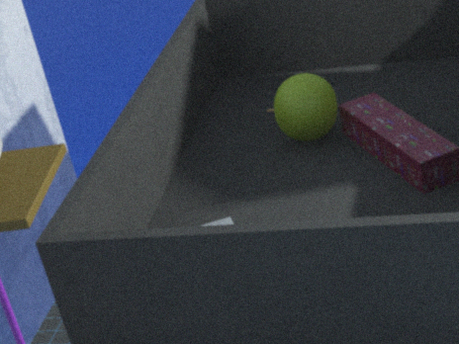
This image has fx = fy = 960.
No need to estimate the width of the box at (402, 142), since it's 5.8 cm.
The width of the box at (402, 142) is 5.8 cm.
